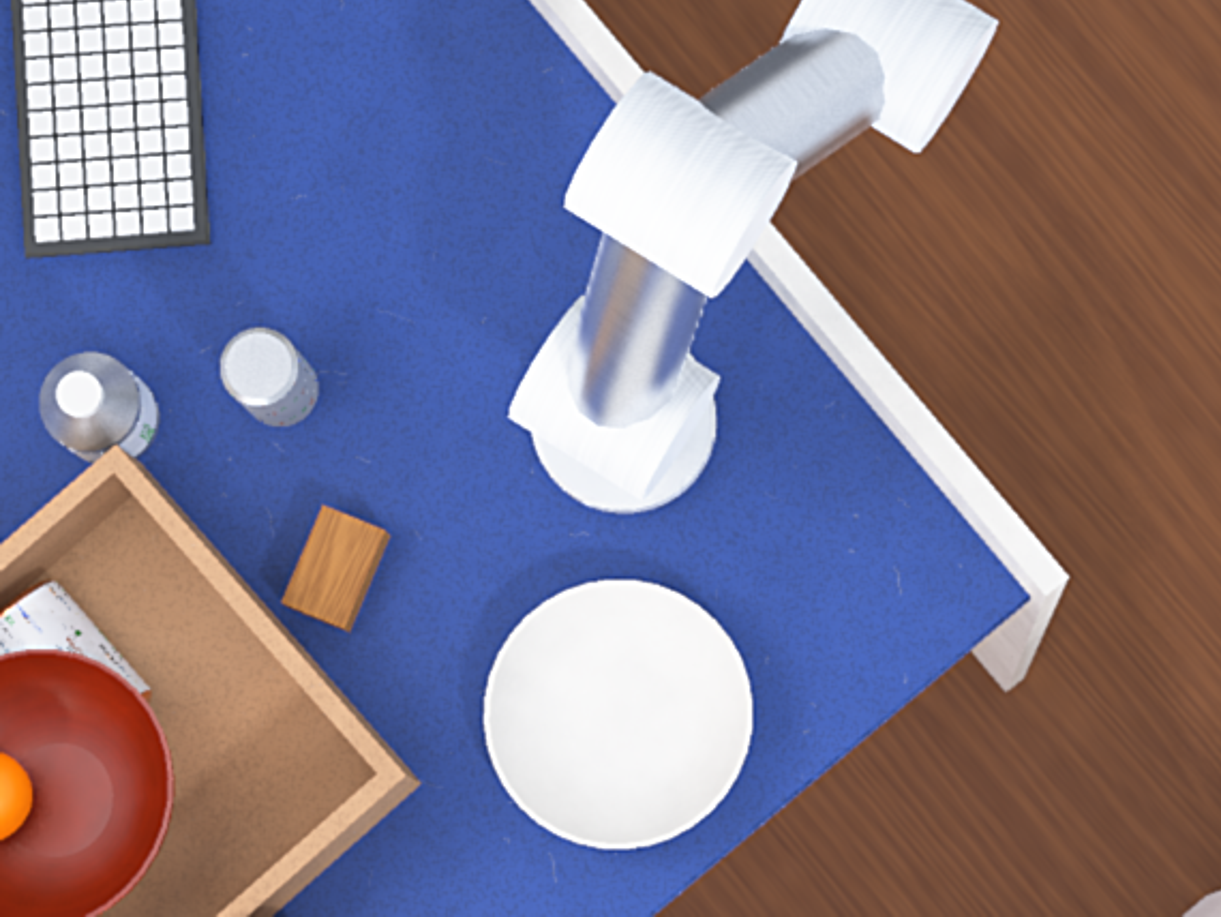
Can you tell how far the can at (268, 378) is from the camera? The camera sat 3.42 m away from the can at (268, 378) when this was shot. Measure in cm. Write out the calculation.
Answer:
Distance ≈ 342.0 cm, as given
There's nothing to calculate: the depth is 342.0 cm.
